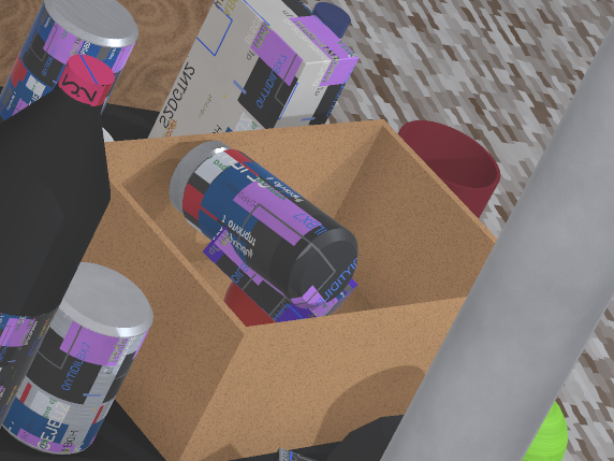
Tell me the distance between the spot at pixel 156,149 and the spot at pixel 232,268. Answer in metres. Straight line: 0.1m.
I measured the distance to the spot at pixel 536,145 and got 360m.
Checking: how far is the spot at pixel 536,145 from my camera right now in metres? Roughly 4.47m. The 360m figure must have the wrong number or unit.
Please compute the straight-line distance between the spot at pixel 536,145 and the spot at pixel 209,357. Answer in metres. About 2.18m apart.
